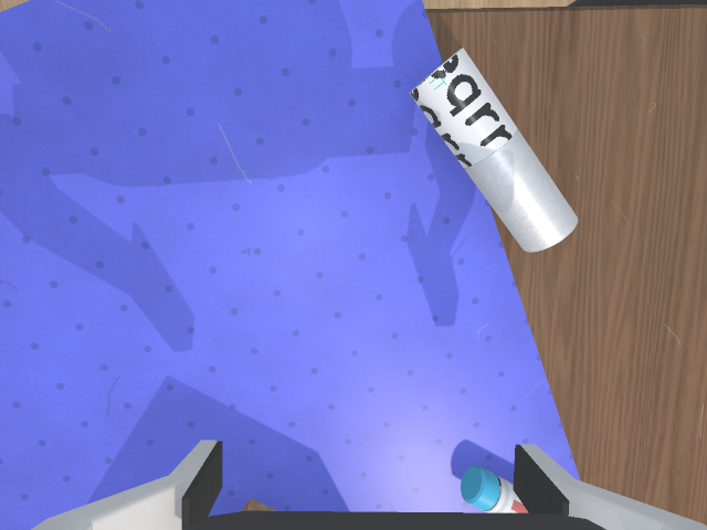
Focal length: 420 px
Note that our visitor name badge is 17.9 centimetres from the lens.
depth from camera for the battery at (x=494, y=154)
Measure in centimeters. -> 13.4 centimetres
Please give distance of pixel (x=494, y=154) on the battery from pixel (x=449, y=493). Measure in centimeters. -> 14.2 centimetres
